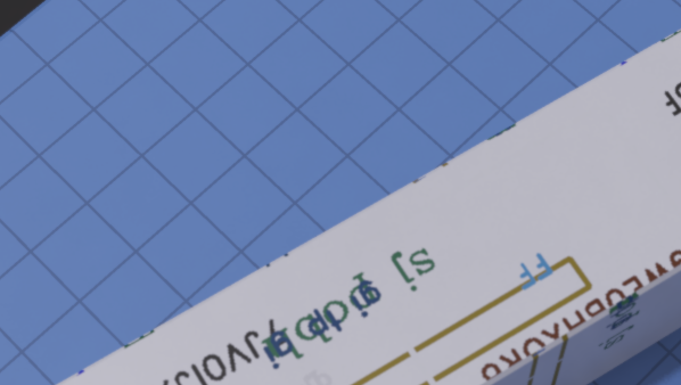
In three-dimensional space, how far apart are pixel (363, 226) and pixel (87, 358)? 2.9 in.
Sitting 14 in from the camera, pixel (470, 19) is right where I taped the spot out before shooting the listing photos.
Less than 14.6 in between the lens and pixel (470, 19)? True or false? True.
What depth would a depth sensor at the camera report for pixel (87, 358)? 13 in.
